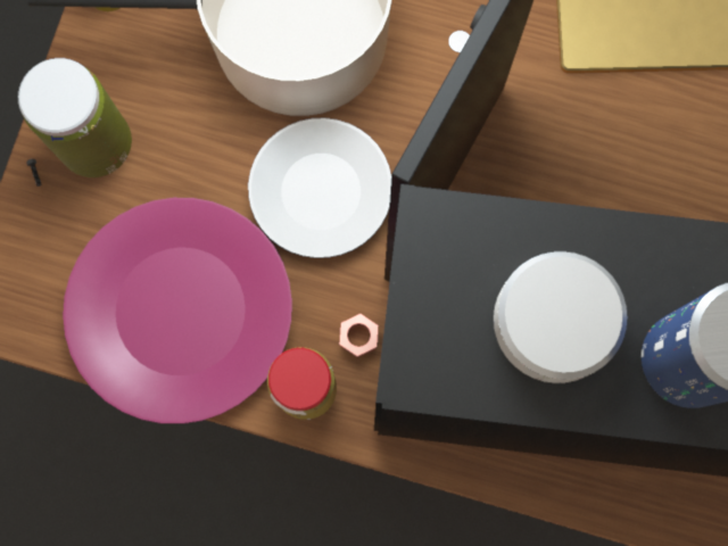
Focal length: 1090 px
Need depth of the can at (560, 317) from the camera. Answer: ~0.716 m.
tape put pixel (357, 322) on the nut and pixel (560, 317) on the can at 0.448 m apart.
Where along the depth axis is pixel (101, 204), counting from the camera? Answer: ~1.189 m.
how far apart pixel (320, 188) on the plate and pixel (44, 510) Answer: ~0.959 m.
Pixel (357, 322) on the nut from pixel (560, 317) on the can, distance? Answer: 0.448 m.
